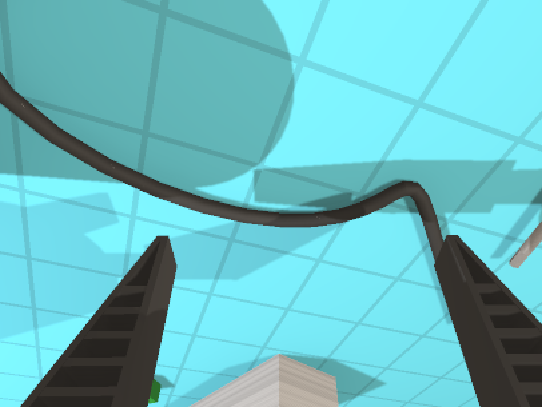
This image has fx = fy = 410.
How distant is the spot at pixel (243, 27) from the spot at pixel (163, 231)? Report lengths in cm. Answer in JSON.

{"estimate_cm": 9.6}

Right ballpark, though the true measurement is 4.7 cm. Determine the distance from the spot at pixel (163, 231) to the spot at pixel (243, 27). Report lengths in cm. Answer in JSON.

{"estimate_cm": 4.7}

